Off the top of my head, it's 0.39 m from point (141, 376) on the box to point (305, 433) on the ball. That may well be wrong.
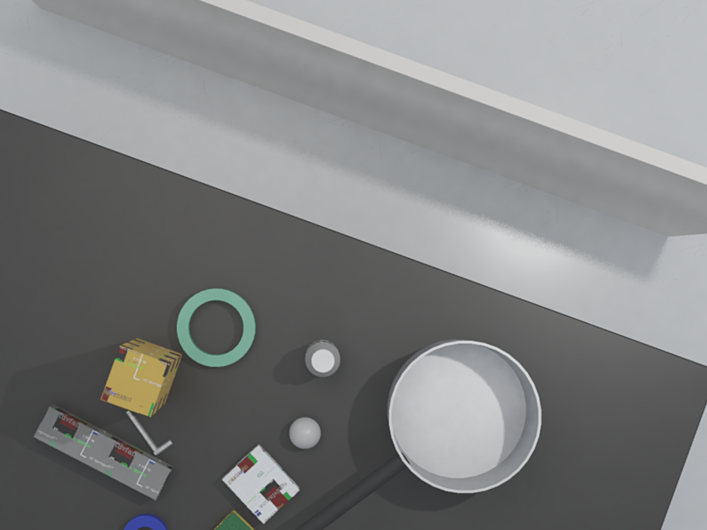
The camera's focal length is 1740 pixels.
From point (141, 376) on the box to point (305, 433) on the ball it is 0.29 m.
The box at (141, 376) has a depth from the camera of 2.17 m.
